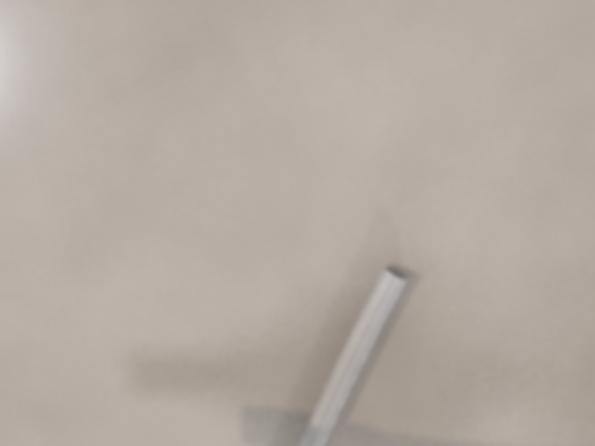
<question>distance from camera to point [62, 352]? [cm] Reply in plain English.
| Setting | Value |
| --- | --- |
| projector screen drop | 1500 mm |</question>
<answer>It's 19.3 centimeters away.</answer>
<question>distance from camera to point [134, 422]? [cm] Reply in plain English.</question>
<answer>Looks like 19.9 centimeters.</answer>
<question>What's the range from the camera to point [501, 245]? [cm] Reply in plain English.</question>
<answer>18.7 centimeters, roughly.</answer>
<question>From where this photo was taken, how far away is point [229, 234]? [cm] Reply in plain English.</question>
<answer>18.5 centimeters from the camera.</answer>
